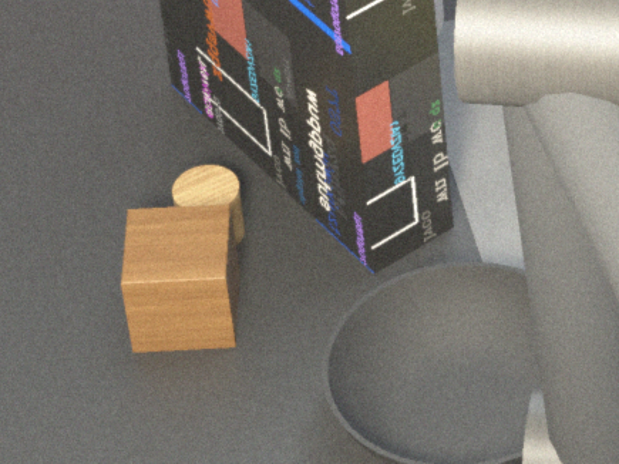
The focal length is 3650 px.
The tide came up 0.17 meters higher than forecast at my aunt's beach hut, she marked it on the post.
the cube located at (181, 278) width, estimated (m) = 0.06
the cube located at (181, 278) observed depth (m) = 1.88
